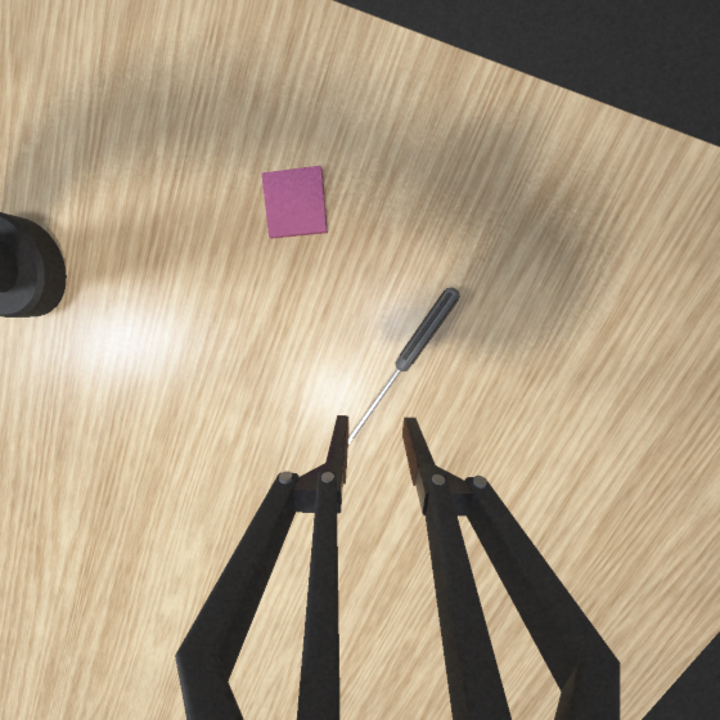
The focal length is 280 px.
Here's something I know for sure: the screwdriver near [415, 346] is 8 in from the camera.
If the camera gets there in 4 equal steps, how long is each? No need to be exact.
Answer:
2 in.
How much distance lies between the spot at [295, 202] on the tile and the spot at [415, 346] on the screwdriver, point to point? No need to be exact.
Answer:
Approximately 5 in.
